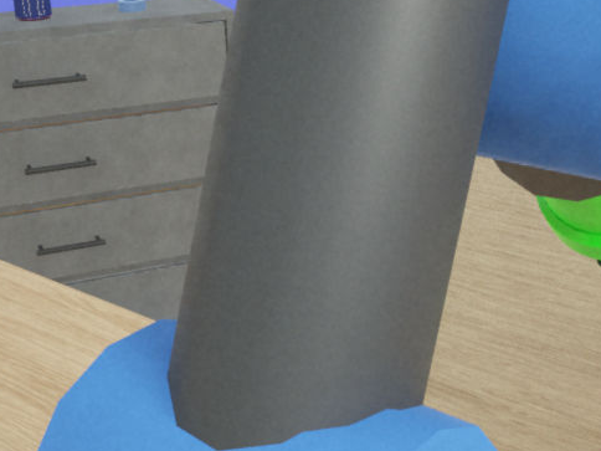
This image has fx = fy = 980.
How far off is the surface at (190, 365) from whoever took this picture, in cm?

Its depth is about 28.1 centimeters.

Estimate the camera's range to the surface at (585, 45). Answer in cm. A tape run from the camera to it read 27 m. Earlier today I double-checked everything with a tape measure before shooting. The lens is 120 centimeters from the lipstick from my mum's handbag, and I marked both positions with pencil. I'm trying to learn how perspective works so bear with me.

27 m can't be right. It looks like about 27.3 centimeters.

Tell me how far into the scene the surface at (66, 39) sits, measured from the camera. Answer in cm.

It's roughly 175.2 centimeters from the lens.

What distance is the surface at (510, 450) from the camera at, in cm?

Approximately 188.1 centimeters.

